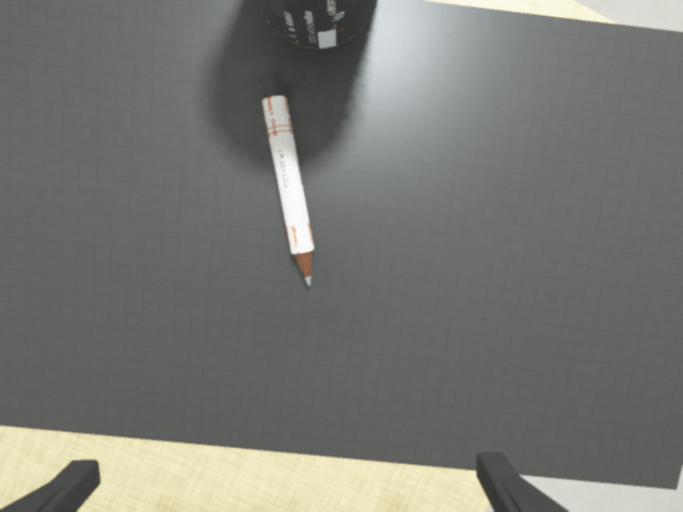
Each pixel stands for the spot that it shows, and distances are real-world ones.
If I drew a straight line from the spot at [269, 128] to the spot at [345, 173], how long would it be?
around 5 cm

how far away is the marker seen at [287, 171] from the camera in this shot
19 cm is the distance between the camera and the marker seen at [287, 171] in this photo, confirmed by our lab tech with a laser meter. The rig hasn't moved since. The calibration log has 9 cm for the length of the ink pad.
19 cm

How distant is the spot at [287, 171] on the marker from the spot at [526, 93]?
around 13 cm

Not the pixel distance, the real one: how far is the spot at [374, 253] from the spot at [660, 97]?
around 17 cm

